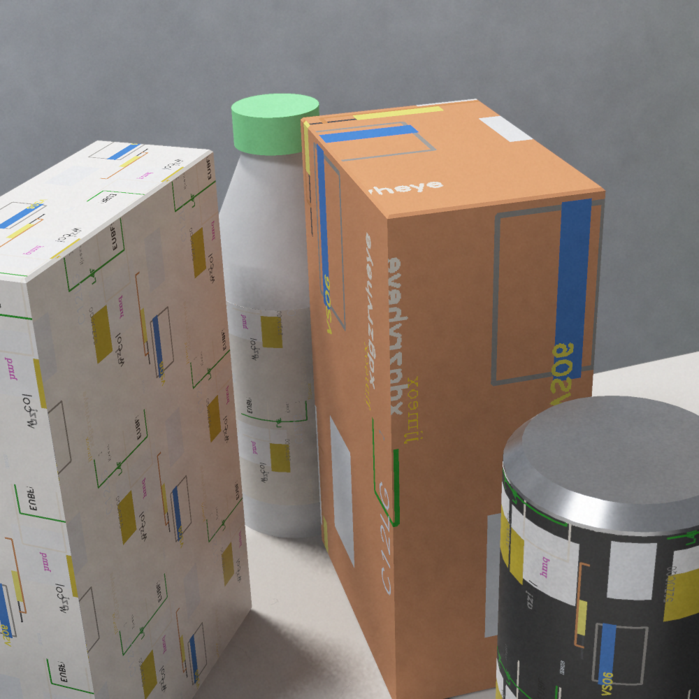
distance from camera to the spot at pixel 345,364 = 38 cm
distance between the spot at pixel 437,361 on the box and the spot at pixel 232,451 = 9 cm
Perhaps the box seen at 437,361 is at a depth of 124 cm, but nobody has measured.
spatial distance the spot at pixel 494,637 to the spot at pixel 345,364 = 10 cm
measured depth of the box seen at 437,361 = 33 cm
